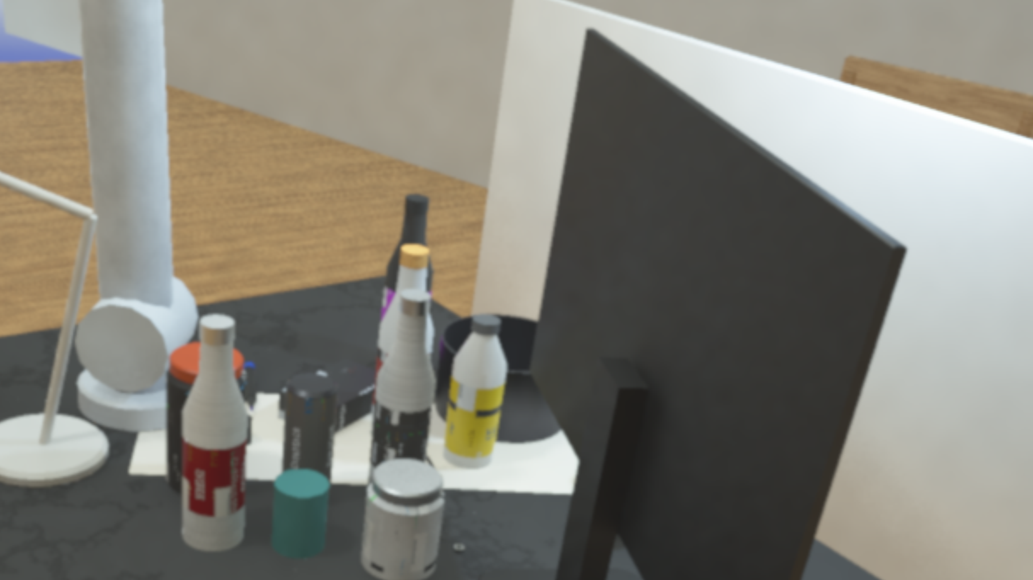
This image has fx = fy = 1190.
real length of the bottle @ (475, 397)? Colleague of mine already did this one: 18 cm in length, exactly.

18 cm.

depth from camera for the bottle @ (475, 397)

About 131.6 cm.

